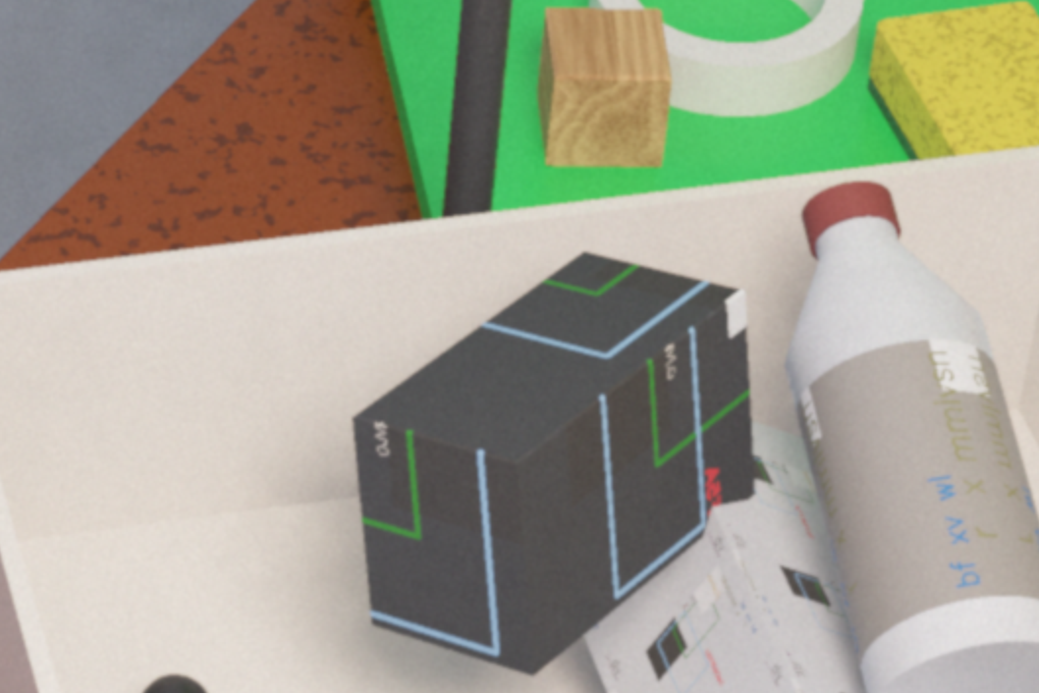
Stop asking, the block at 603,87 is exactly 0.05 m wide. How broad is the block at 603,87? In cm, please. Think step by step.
Real span = 5.0 cm, as given
There's nothing to calculate: the width is 5.0 cm.
